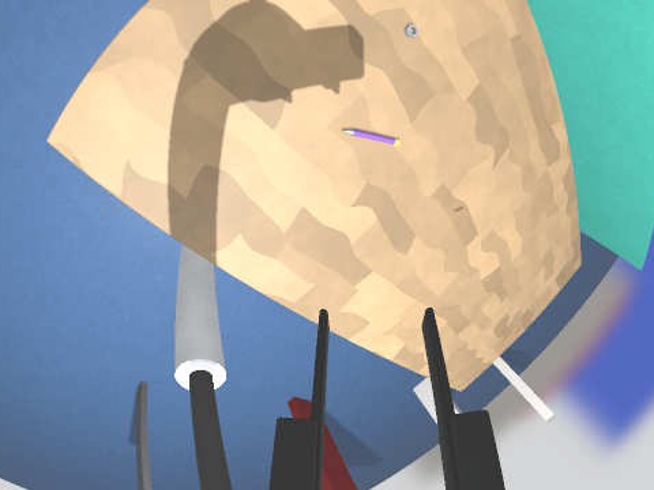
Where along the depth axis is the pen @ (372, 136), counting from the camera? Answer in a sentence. Measured from the camera, the pen @ (372, 136) is 38.1 cm away.
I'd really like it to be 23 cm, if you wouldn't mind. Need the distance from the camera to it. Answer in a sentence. Along the camera's viewing axis, the pen @ (372, 136) is 38.1 cm out.
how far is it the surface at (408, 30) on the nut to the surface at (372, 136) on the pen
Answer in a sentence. The surface at (408, 30) on the nut and the surface at (372, 136) on the pen are 14.9 cm apart.
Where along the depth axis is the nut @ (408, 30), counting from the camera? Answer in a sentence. In camera coordinates, the nut @ (408, 30) has a depth of 31.8 cm.
